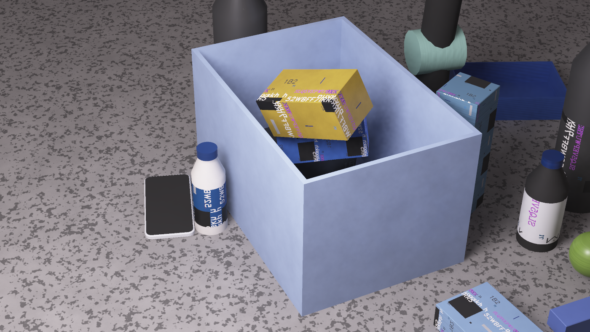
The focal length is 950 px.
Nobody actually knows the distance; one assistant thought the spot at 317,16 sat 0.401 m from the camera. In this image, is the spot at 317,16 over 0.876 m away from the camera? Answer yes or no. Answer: yes
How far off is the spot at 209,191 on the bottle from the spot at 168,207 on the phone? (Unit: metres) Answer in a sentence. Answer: The Euclidean distance from the spot at 168,207 on the phone to the spot at 209,191 on the bottle measures 0.117 m.
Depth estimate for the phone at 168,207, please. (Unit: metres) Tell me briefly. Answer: The phone at 168,207 is at a depth of 1.448 m.
